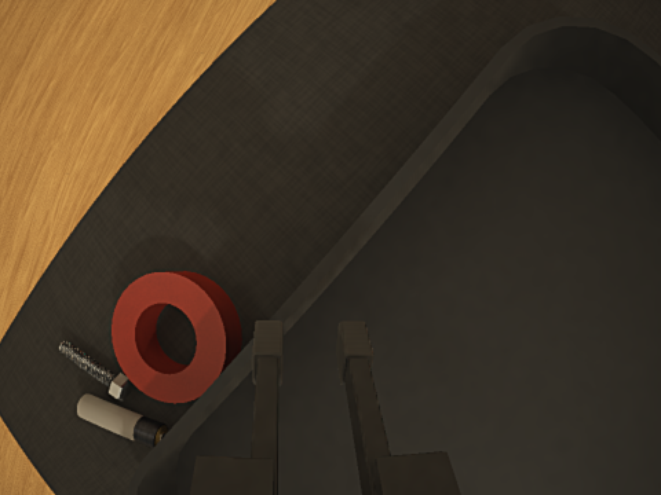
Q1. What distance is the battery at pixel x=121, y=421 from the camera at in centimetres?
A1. Roughly 18.2 centimeters

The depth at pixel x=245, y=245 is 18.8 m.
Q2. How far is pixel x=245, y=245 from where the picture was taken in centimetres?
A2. It looks closer to 18.8 centimeters, so I'd double-check that 18.8 m.

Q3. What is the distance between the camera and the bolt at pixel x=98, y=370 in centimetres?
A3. Roughly 18.9 centimeters

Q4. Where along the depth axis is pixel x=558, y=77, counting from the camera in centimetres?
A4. Roughly 16.6 centimeters

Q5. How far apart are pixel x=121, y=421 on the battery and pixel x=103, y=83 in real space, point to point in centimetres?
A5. Roughly 145.3 centimeters

